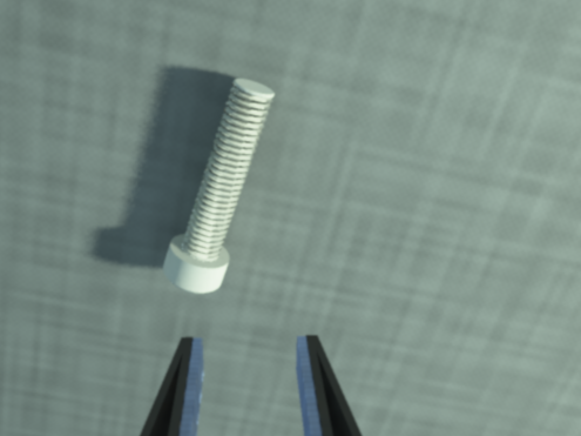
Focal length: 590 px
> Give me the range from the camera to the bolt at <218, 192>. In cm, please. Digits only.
16.5
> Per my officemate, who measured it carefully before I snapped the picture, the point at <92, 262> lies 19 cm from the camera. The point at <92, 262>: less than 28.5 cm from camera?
yes
